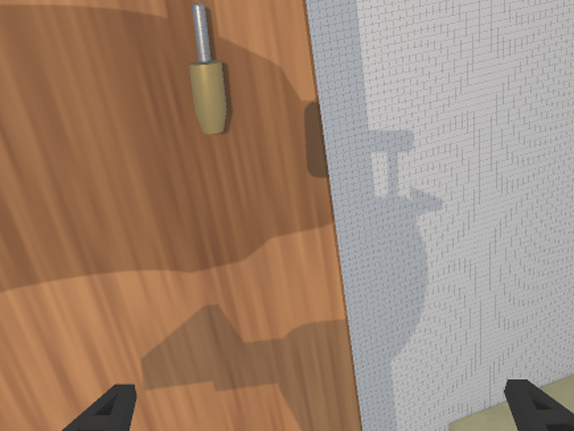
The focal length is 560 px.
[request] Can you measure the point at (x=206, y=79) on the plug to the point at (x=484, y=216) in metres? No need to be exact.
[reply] 1.13
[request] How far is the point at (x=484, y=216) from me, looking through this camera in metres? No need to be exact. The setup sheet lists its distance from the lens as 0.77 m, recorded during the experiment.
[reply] 0.77
